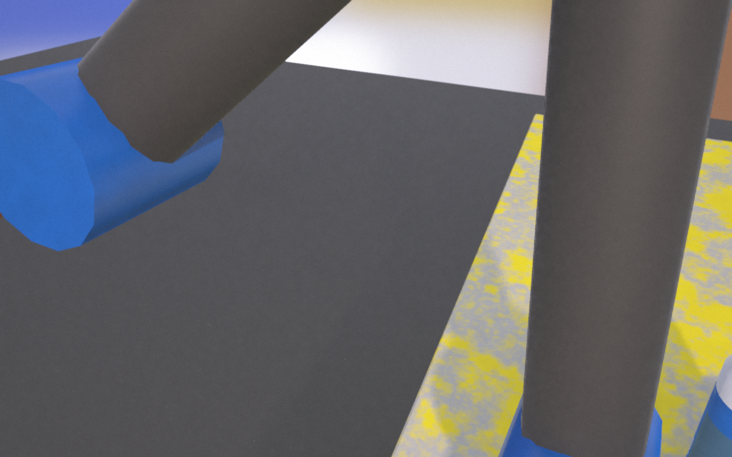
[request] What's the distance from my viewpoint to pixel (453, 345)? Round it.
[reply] Pixel (453, 345) sits 0.55 metres from the camera.
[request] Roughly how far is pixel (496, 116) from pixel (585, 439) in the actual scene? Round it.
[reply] The vector from pixel (496, 116) to pixel (585, 439) has a length of 3.91 metres.
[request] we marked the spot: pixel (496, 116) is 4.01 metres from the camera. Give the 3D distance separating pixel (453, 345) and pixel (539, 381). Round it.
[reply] The segment joining pixel (453, 345) and pixel (539, 381) has a length of 0.28 metres.
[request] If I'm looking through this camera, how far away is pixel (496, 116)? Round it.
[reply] Seen from the camera, pixel (496, 116) lies at a depth of 4.01 metres.
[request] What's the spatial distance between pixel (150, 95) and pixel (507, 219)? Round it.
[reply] As the crow flies, pixel (150, 95) to pixel (507, 219) is 0.6 metres.
